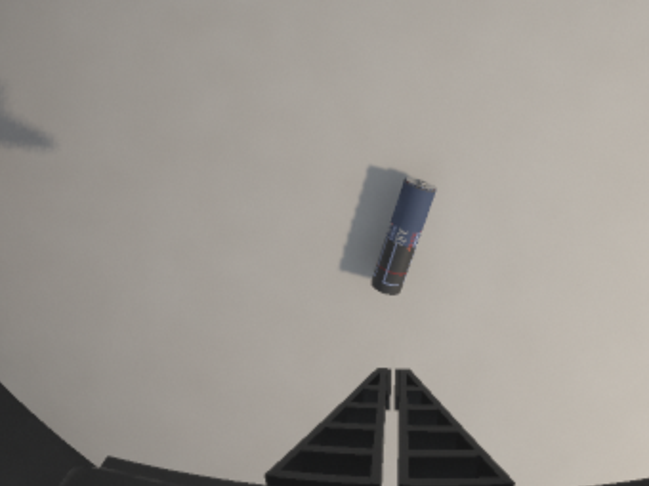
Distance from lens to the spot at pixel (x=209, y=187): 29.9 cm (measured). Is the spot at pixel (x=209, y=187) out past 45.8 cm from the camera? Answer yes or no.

no

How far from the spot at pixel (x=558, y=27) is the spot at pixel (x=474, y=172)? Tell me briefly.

10.5 cm

